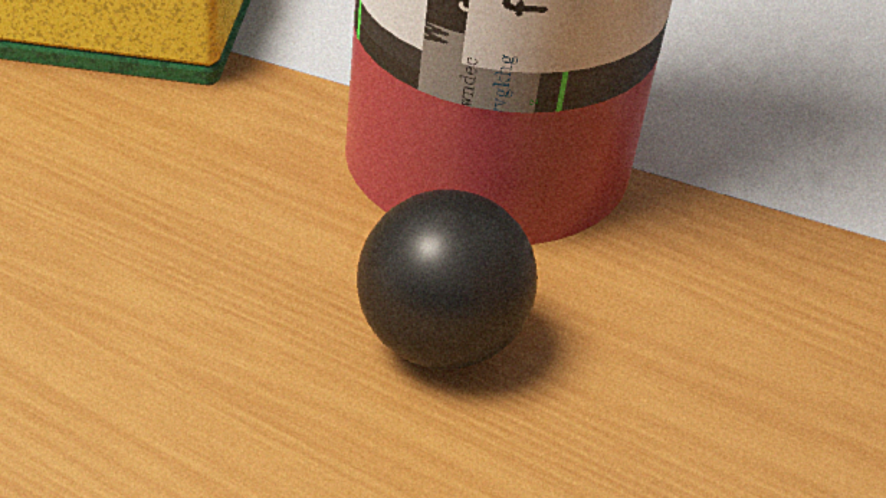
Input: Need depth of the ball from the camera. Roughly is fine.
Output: roughly 30 cm
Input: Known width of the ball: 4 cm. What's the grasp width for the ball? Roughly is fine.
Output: 4 cm
